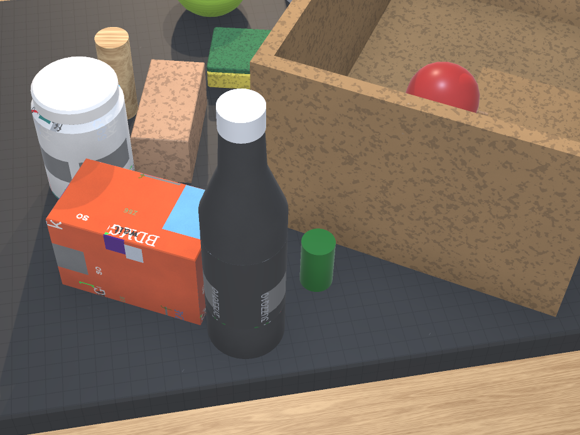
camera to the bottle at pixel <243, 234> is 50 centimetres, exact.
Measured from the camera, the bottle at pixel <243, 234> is 50 centimetres away.
